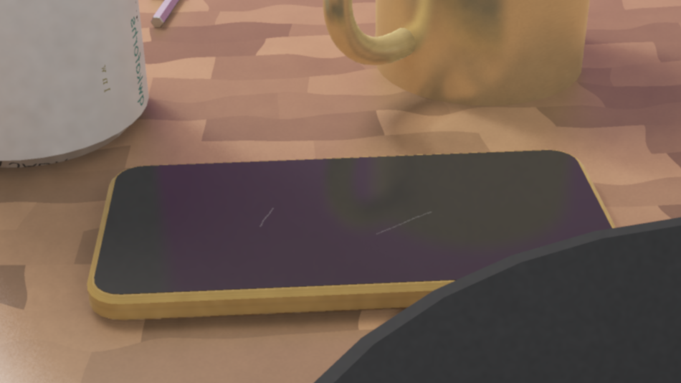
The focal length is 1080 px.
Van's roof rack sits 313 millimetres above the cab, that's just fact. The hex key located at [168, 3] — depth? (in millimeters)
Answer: 459
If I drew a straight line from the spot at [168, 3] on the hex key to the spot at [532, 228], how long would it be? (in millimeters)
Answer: 220
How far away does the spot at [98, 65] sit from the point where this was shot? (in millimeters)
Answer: 341
